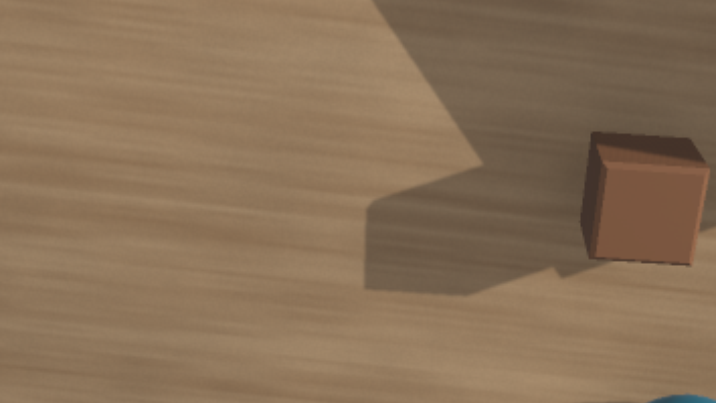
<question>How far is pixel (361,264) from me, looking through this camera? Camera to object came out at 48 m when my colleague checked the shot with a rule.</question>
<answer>Roughly 0.224 m. The 48 m figure must have the wrong number or unit.</answer>
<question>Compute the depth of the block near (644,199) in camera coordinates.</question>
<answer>0.186 m</answer>
